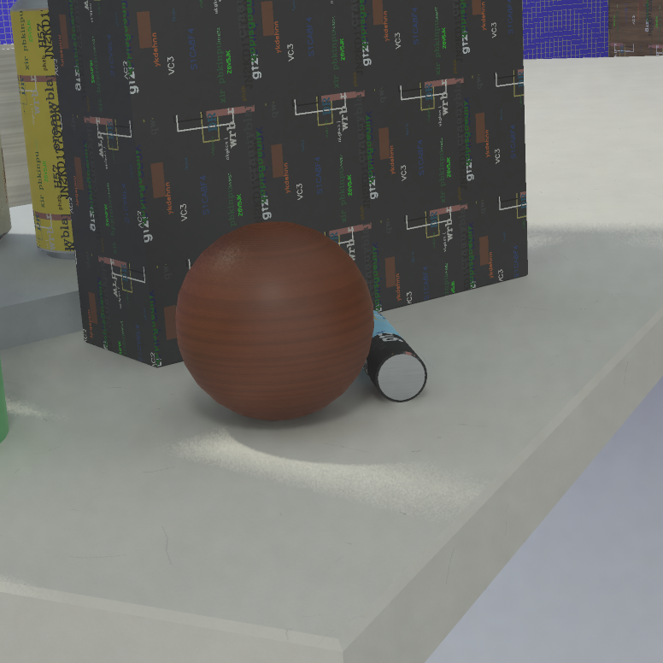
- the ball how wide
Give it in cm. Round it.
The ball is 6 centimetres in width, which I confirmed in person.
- 6 centimetres
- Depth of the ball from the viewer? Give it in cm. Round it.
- ~42 centimetres
